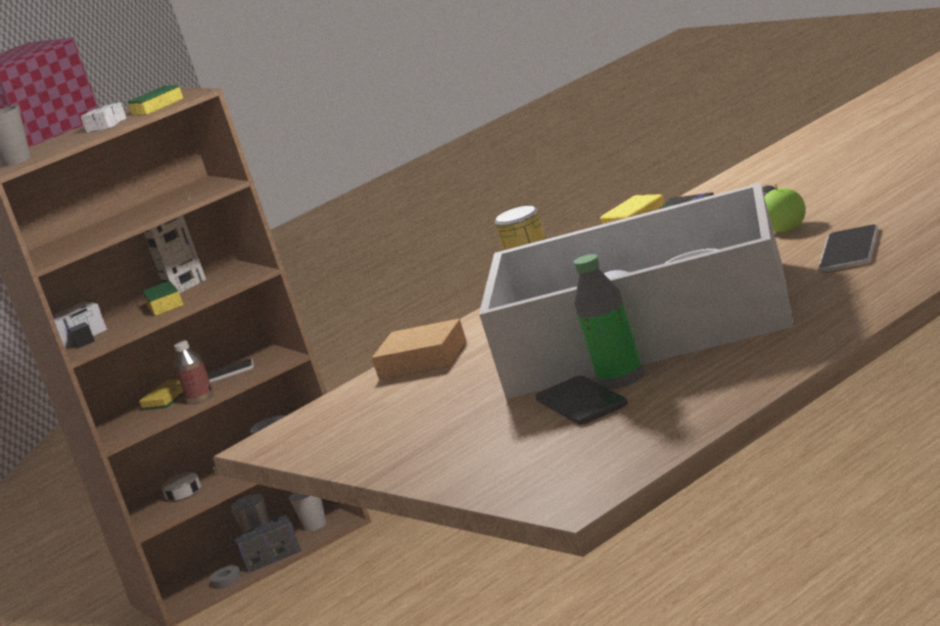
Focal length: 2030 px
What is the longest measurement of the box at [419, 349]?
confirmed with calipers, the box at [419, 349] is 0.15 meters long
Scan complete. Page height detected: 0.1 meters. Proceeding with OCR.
0.15 meters

